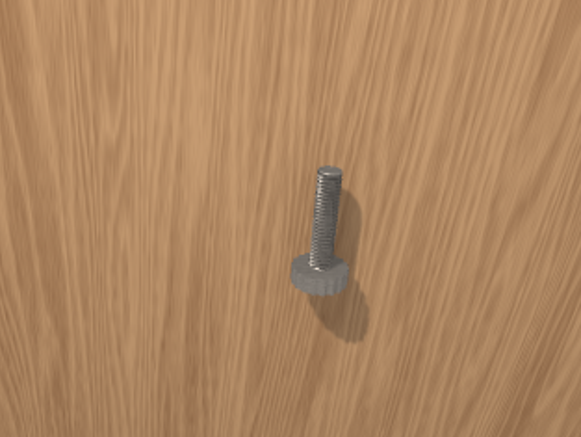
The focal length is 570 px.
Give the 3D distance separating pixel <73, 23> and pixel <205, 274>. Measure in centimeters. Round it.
around 11 cm
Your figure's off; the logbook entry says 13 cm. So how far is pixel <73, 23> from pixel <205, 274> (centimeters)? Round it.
13 cm
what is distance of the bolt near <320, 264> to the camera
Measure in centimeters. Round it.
around 27 cm
